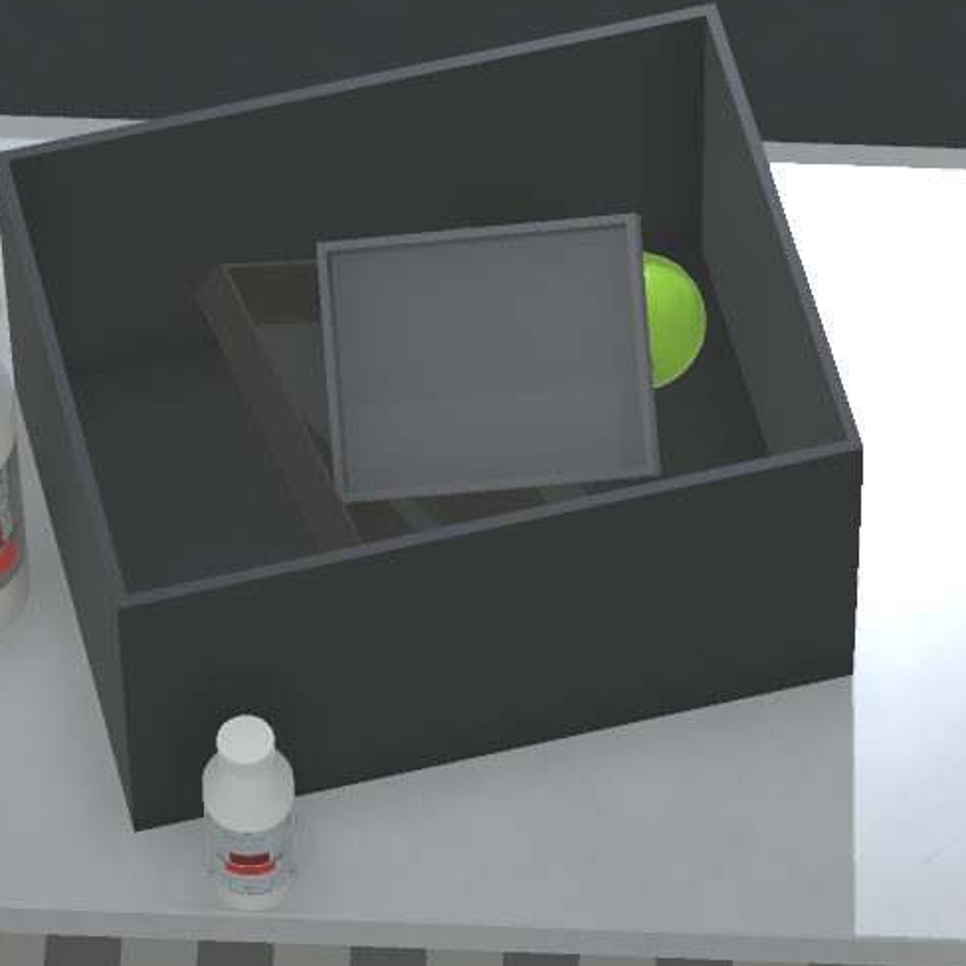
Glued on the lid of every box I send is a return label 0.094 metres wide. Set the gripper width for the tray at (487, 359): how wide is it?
approx. 0.17 metres
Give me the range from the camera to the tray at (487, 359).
approx. 4.59 metres
